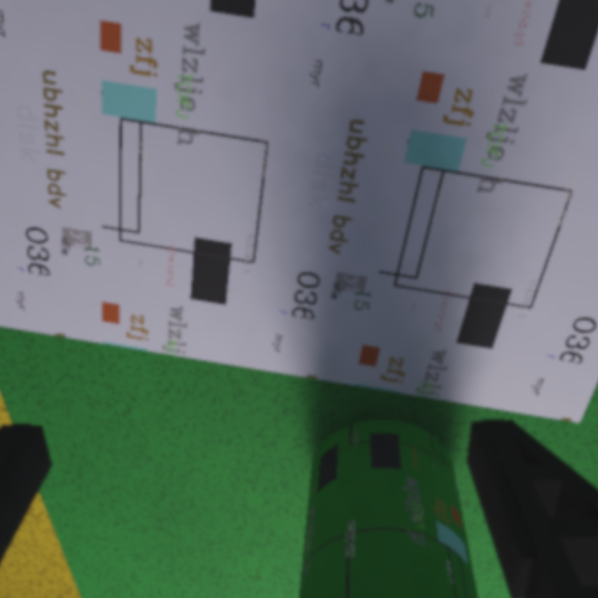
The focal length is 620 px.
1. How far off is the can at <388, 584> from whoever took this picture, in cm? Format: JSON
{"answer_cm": 22.8}
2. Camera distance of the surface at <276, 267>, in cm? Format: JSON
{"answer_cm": 28}
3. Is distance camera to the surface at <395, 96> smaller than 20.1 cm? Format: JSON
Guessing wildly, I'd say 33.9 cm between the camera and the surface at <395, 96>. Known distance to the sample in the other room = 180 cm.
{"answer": false}
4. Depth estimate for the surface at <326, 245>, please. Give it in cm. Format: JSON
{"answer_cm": 27.2}
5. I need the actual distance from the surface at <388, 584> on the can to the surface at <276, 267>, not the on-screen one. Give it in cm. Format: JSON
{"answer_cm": 13.5}
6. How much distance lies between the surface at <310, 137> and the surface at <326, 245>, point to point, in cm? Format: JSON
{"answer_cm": 4.8}
